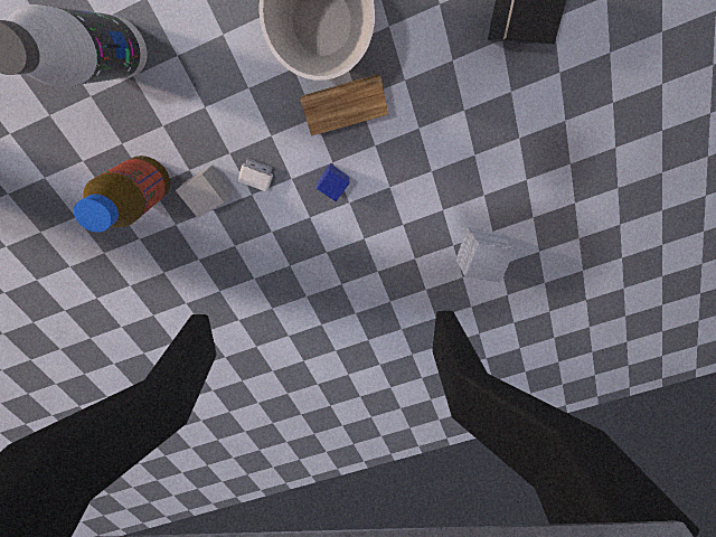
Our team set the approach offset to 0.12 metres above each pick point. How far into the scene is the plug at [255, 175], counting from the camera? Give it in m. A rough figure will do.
~0.43 metres

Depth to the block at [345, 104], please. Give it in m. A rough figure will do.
~0.38 metres

